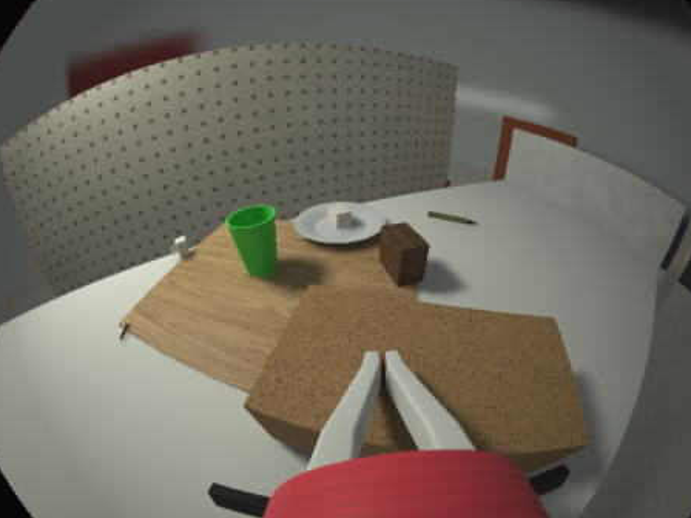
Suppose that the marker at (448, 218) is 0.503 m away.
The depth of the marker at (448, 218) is 0.503 m.
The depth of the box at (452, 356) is 0.163 m.
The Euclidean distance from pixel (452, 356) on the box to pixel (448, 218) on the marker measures 0.398 m.
